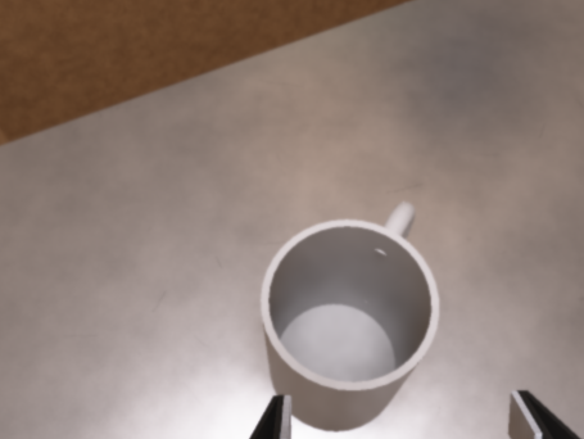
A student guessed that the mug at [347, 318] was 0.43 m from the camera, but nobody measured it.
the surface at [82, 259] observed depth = 0.367 m
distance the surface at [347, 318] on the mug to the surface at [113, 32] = 0.555 m
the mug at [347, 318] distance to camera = 0.346 m
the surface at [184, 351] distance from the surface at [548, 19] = 0.359 m
